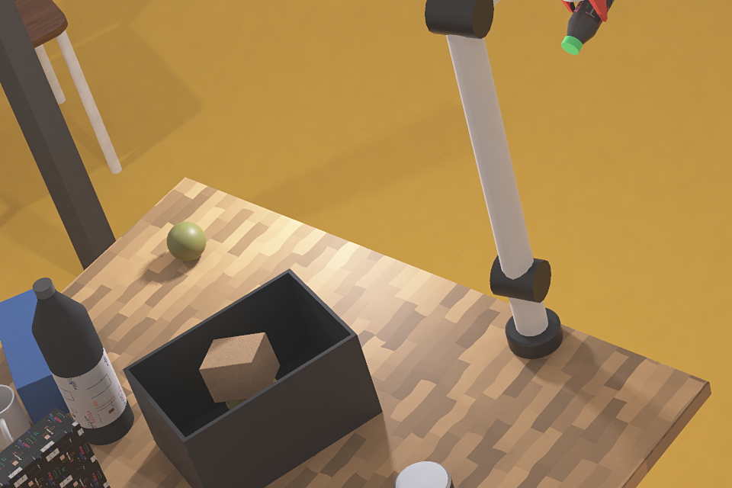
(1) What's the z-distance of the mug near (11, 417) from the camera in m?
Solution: 3.12
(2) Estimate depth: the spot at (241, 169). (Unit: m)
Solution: 4.79
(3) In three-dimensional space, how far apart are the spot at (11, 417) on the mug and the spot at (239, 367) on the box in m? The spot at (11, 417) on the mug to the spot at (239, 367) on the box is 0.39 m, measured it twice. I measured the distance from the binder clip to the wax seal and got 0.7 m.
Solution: 0.39
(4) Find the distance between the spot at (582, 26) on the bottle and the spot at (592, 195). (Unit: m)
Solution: 1.33
